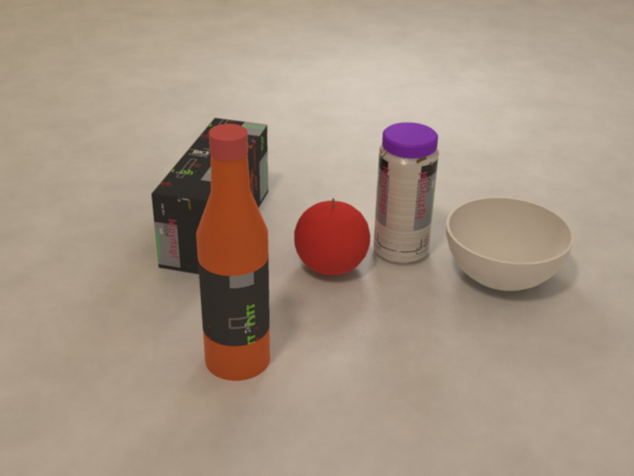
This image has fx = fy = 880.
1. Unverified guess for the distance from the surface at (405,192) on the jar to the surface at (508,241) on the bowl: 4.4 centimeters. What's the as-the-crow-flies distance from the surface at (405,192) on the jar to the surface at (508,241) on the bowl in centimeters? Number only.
14.8
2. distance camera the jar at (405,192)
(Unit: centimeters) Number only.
89.1
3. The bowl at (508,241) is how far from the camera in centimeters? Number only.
96
